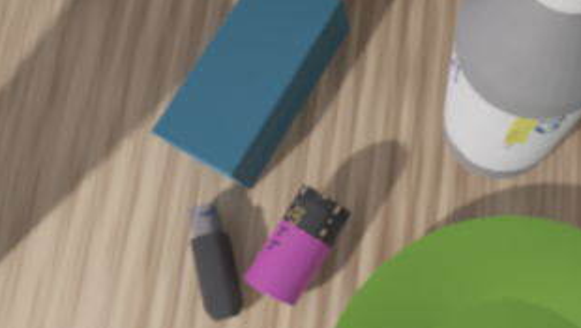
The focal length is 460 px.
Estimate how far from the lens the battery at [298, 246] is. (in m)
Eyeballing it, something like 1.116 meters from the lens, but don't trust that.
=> 0.204 meters
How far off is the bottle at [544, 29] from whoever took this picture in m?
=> 0.119 meters
